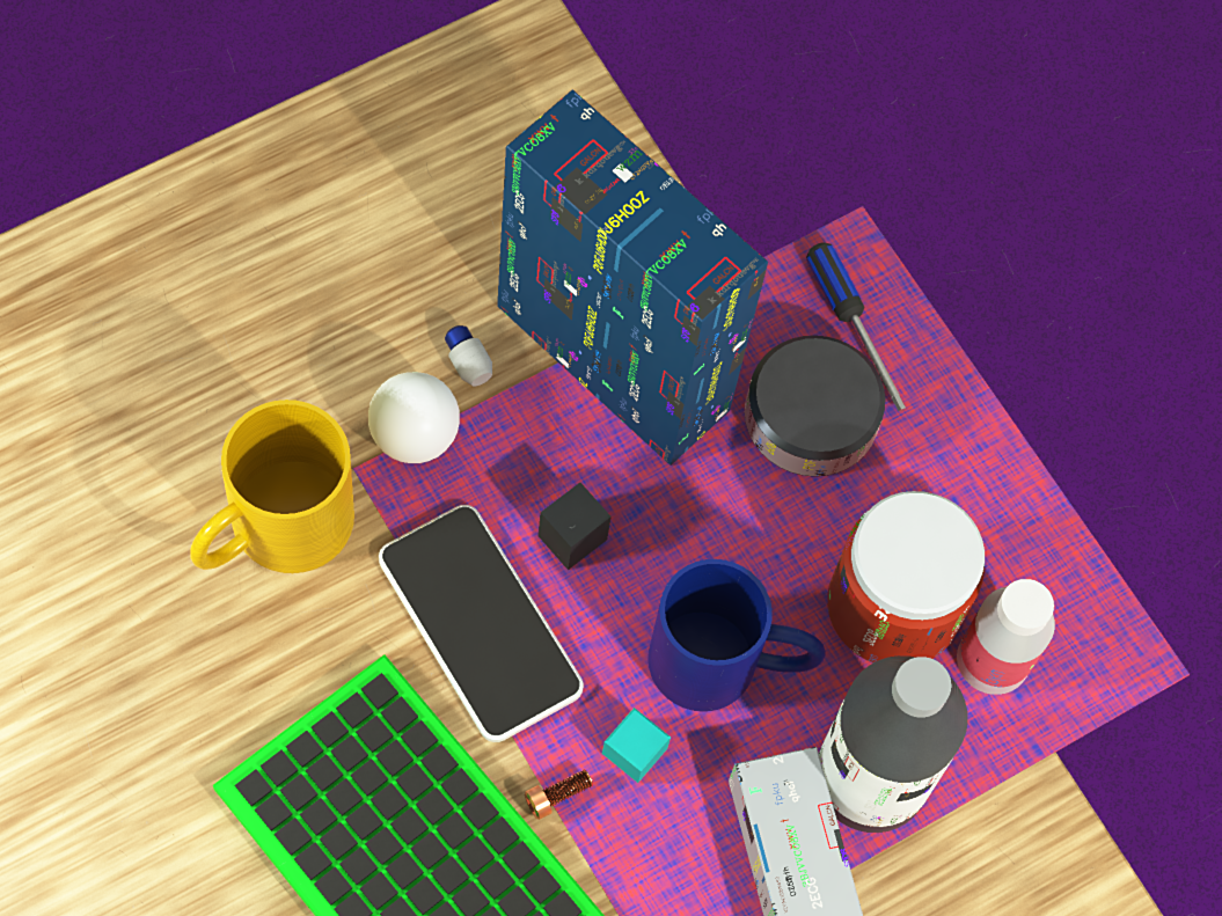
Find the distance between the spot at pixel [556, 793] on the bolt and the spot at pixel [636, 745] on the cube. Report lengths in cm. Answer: Around 6cm
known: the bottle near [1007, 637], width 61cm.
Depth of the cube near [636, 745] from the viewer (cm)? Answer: Around 159cm
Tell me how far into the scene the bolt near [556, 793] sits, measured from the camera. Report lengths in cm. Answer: Around 159cm
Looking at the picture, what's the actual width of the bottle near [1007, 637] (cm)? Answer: 61cm can't be right. It looks like about 4cm.
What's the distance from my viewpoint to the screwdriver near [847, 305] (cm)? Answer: Around 171cm
